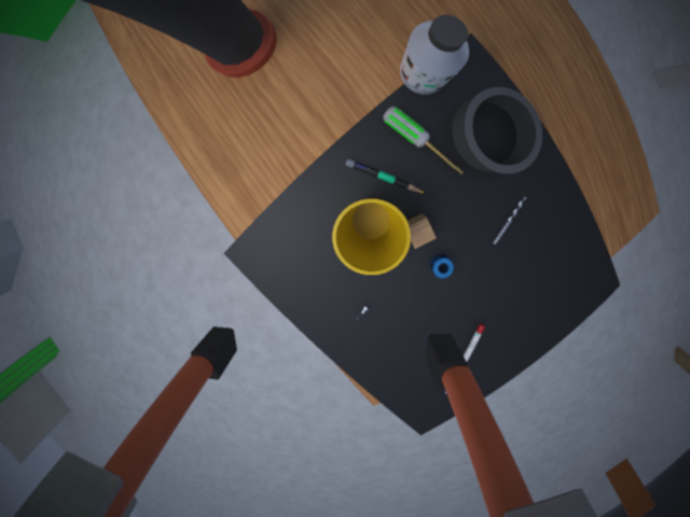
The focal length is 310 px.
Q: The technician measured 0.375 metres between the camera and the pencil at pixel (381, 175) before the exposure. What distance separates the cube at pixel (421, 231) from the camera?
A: 0.372 metres
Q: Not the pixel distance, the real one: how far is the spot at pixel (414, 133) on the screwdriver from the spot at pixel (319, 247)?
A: 0.194 metres
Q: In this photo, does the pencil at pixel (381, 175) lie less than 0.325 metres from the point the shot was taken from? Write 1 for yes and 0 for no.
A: 0
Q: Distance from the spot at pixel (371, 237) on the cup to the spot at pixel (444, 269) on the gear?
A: 0.109 metres
